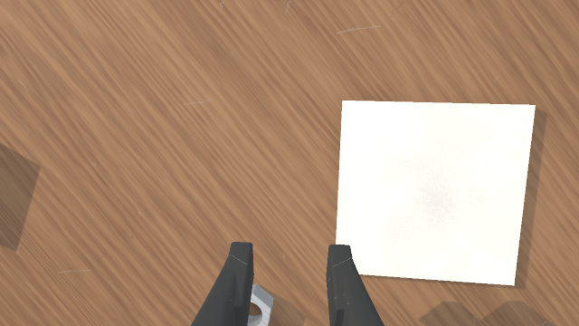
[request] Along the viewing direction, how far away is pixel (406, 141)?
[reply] 16.2 centimetres
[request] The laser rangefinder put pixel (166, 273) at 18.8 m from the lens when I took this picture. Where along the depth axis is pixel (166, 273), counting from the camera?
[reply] I think there's been a mix-up: it looks like 18.8 centimetres, not 18.8 m.
